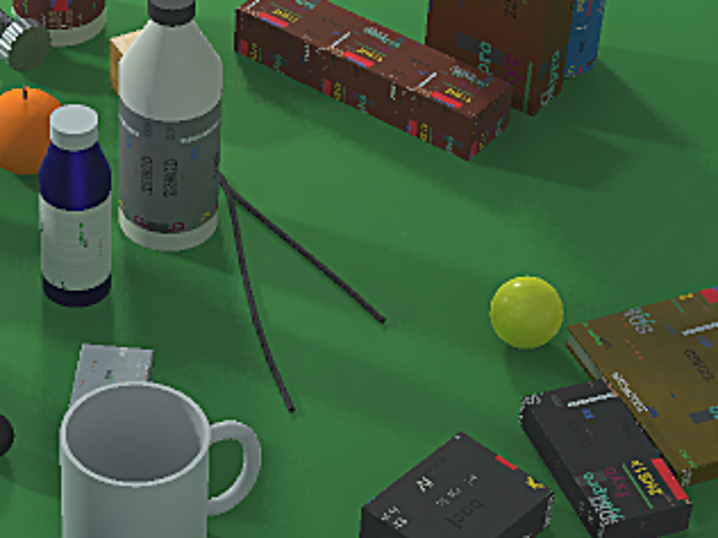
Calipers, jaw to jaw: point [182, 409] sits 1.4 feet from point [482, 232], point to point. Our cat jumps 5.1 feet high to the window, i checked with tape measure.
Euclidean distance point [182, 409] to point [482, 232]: 1.4 feet
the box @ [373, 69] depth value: 7.2 feet
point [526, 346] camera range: 6.5 feet
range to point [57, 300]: 6.6 feet
